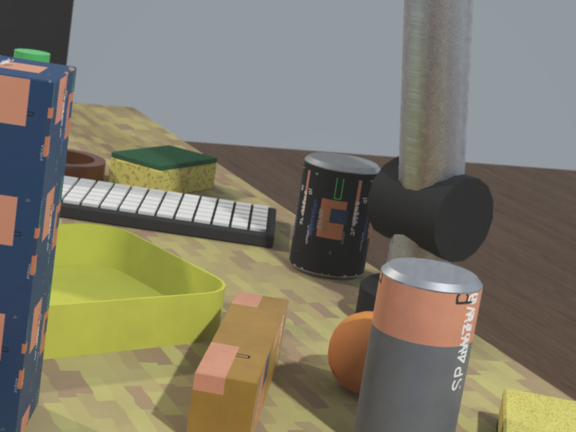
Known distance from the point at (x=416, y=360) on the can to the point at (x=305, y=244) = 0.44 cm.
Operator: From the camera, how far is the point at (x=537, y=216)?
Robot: 5.463 m
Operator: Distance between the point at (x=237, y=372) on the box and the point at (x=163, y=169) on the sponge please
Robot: 0.665 m
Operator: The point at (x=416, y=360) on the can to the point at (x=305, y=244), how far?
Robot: I think there's been a mix-up: it looks like 0.437 m, not 0.44 cm.
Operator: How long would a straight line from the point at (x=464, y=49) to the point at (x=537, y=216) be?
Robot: 4.507 m
